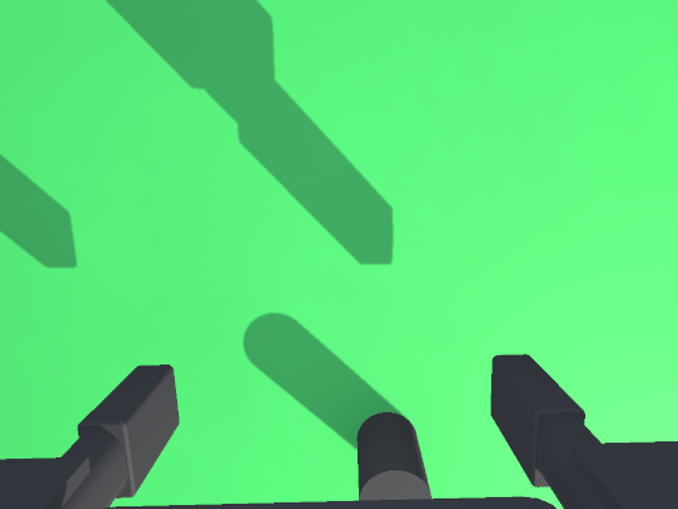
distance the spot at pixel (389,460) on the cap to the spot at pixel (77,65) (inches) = 5.3
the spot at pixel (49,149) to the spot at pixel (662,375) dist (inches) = 7.5
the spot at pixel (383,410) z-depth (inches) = 5.6
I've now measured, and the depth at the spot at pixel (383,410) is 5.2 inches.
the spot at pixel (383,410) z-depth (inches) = 5.2
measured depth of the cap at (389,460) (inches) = 4.4
